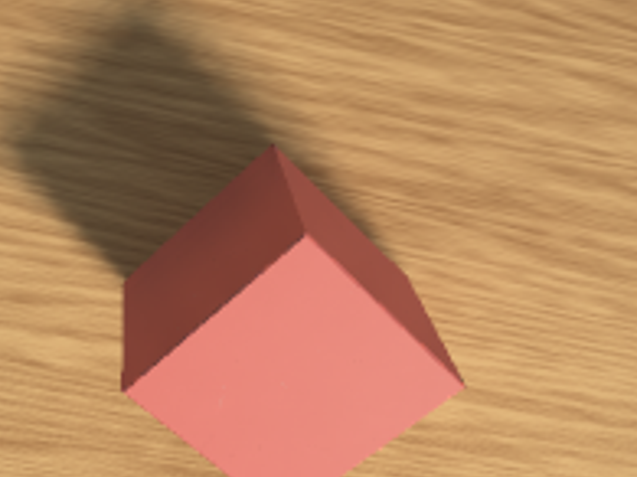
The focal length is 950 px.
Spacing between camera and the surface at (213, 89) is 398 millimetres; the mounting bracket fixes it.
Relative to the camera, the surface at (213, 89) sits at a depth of 398 millimetres.
